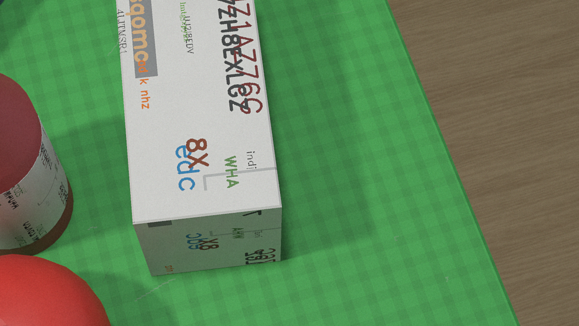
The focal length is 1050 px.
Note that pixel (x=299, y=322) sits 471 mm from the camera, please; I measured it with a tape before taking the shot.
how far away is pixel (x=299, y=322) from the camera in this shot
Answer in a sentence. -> The depth is 471 mm.
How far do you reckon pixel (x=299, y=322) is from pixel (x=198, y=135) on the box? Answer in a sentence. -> It comes to 102 mm.
